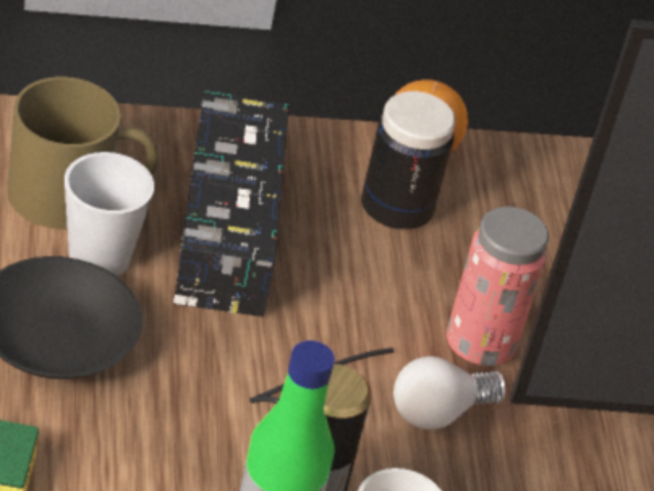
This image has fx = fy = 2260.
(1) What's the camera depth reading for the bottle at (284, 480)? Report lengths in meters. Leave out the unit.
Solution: 1.59
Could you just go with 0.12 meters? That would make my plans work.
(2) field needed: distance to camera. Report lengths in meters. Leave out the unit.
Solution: 1.59
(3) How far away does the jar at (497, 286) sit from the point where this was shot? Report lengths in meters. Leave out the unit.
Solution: 1.82
